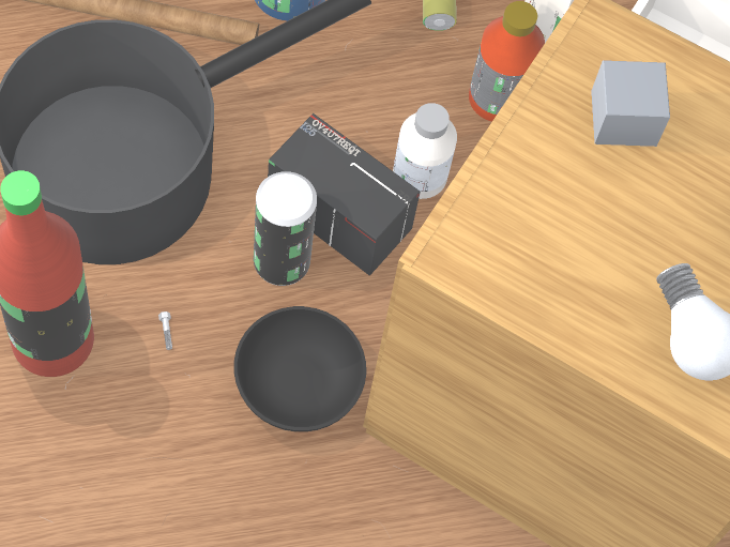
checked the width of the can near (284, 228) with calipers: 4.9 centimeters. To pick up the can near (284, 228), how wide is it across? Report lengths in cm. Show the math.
Physical size = 4.9 cm (as stated)
No estimate is needed, so the answer is 4.9 cm.
